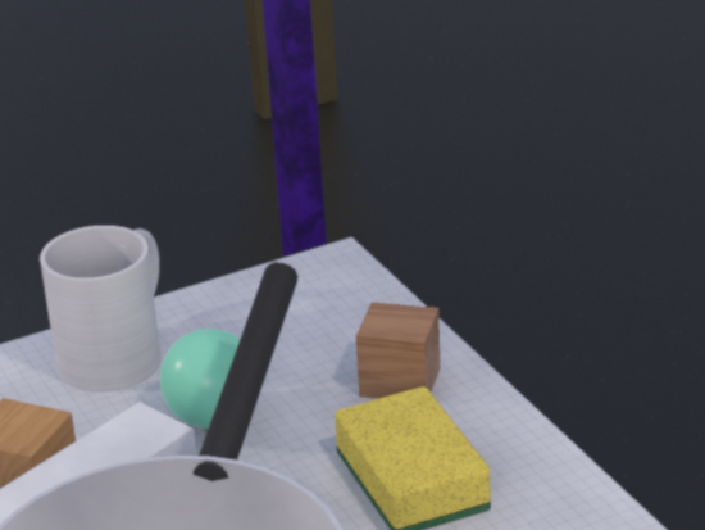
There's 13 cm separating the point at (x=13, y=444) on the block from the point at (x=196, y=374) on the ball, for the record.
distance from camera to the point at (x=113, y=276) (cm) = 137
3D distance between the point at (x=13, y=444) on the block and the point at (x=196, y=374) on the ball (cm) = 13
